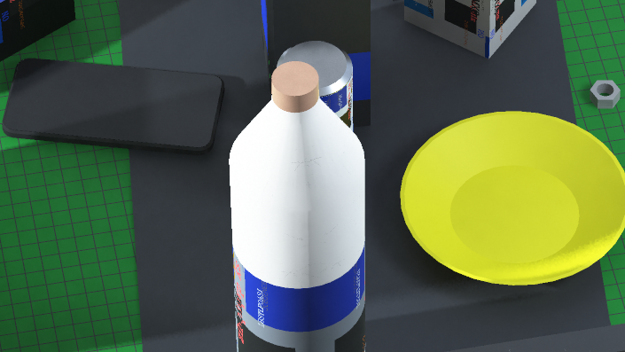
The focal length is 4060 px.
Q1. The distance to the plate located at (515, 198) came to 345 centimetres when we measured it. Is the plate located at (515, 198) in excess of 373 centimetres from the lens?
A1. no

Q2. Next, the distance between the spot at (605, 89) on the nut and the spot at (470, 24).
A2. 13 centimetres

